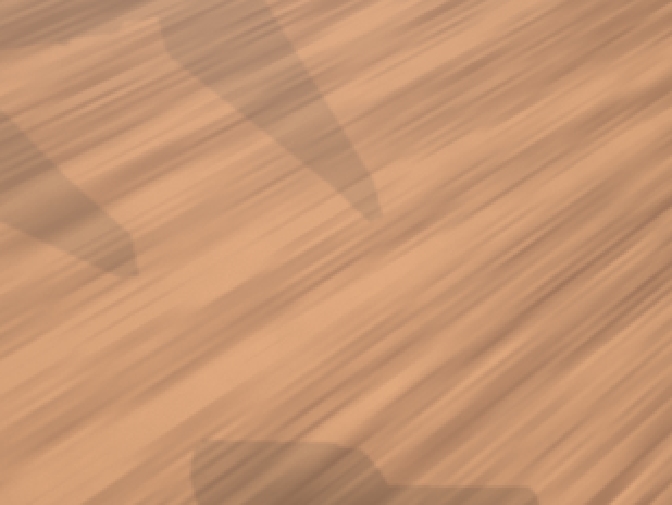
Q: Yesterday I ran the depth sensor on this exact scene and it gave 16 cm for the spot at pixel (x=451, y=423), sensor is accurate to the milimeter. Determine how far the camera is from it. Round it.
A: 16 cm
